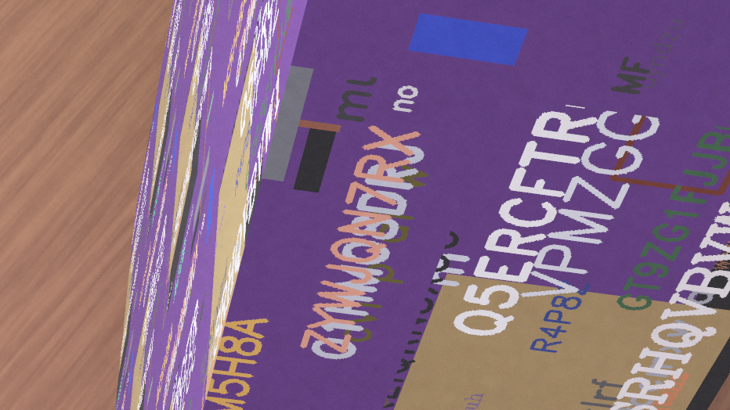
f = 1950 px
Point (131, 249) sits 0.49 m from the camera.
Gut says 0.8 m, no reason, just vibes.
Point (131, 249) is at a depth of 0.49 m.
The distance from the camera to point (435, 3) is 0.17 m.
